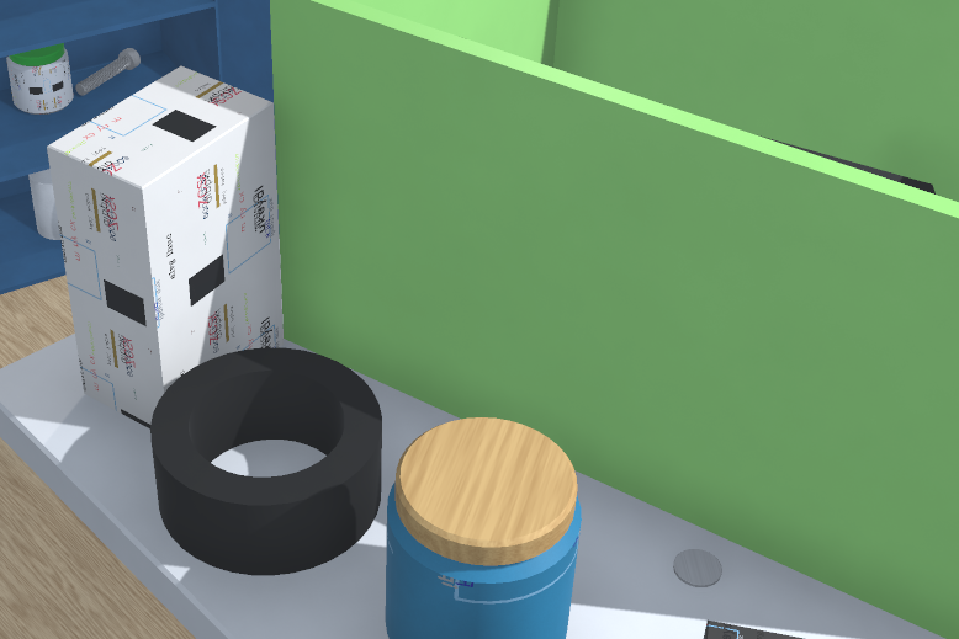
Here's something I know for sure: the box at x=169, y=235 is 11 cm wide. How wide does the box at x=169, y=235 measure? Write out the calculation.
True size ~ 11.0 cm (given)
Answer: 11.0 cm
